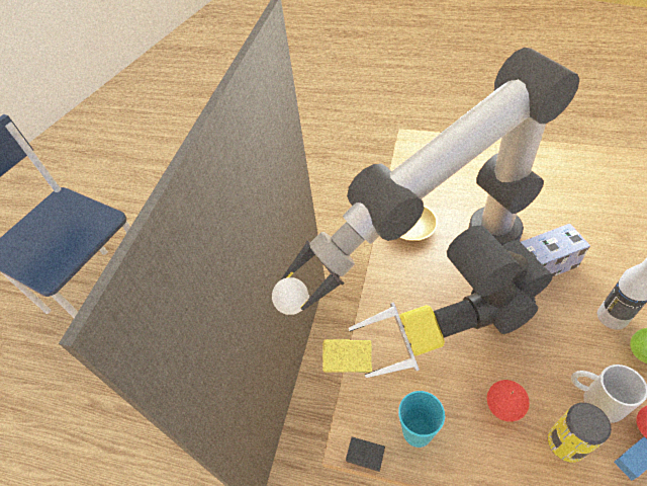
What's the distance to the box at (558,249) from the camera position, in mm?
Approximately 1030 mm.
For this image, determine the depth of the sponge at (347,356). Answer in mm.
Approximately 867 mm.
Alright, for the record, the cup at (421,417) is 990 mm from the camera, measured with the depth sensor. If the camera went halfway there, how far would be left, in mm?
495 mm.
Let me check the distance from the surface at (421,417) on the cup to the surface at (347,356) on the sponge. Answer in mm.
Approximately 211 mm.
